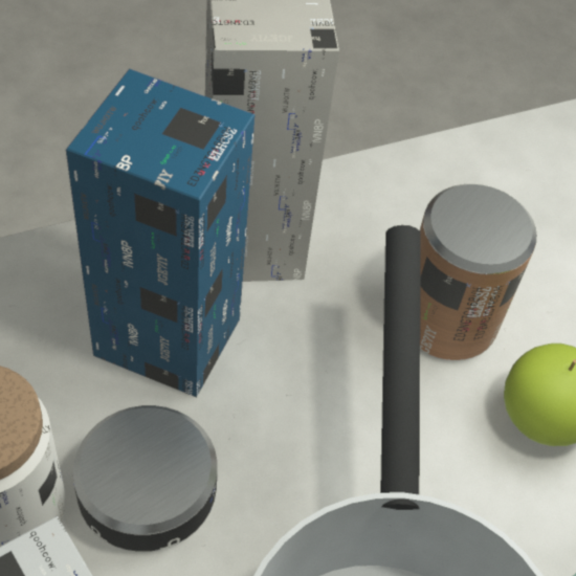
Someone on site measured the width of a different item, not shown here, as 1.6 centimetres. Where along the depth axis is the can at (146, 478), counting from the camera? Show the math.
Physical span: about 8.3 cm
Edge pixels: (73, 478), (216, 478)
Span in pixels = 216 - 73 = 143 px
Focal length: about 1040 px
Depth = focal length * physical span / span in pixels = 1040 * 8.3 / 143 = 60.4 cm
